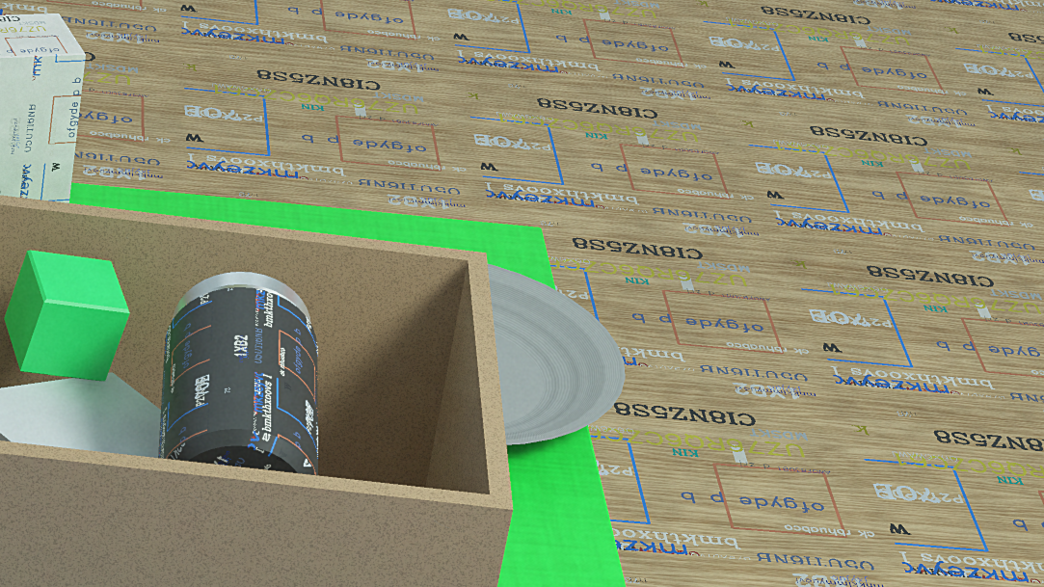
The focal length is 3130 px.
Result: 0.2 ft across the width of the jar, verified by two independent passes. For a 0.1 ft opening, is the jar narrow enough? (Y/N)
N
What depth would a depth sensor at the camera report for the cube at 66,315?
4.2 ft
